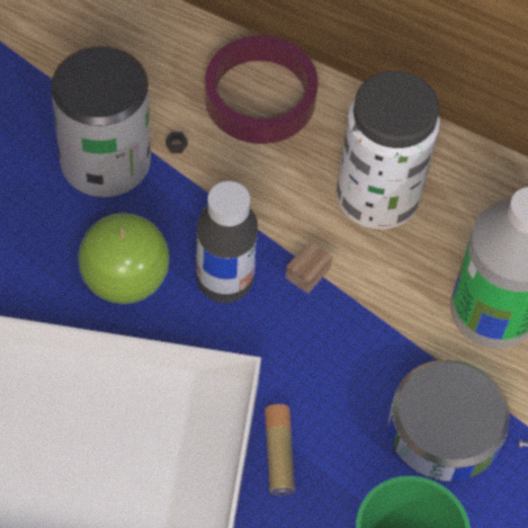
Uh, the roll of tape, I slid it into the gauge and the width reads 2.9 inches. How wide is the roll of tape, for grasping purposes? 2.9 inches.
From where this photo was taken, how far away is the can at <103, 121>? 37 inches.
